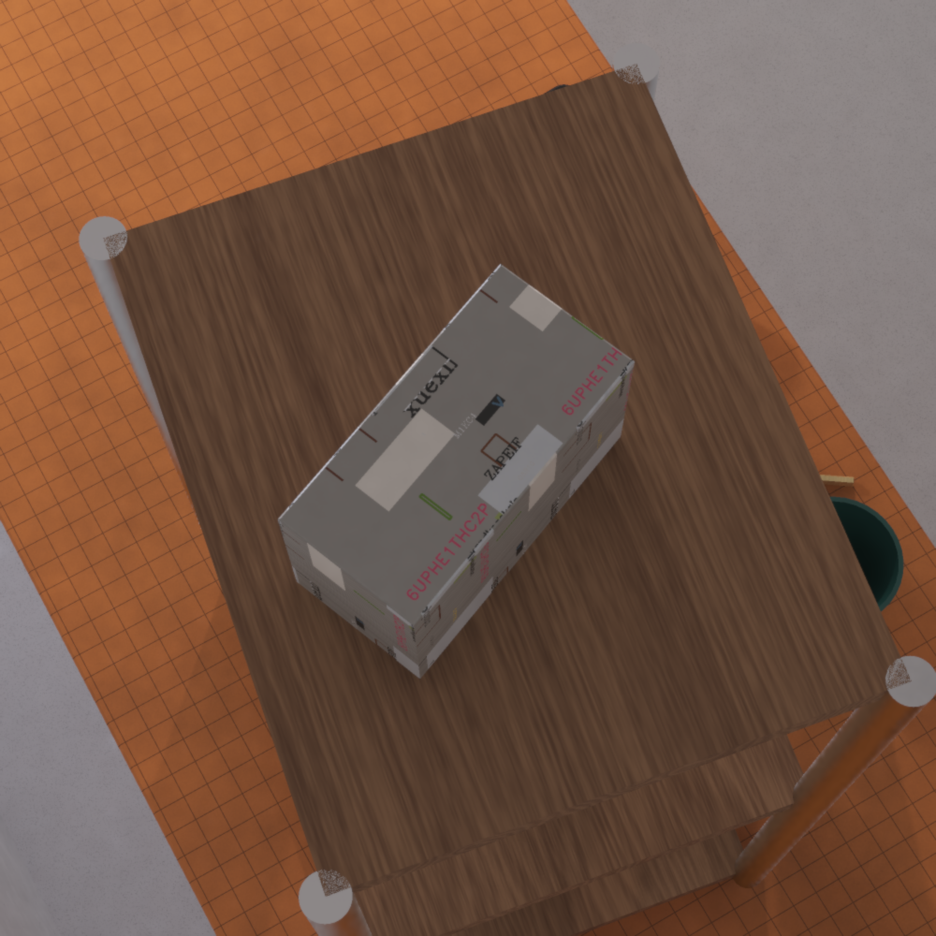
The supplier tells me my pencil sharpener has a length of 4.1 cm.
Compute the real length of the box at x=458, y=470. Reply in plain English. It's 14.4 cm long.
